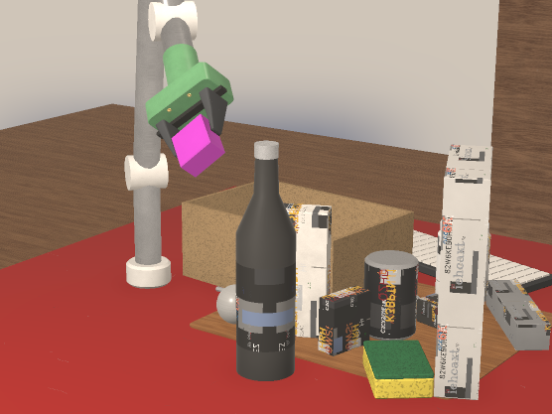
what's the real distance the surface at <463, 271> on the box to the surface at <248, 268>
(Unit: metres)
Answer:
0.3 m
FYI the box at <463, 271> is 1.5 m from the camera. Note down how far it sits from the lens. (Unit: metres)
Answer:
1.5 m
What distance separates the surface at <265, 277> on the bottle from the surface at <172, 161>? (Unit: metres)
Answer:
5.2 m
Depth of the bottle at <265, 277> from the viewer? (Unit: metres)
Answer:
1.6 m
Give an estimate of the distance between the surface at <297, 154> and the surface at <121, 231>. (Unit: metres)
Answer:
4.7 m
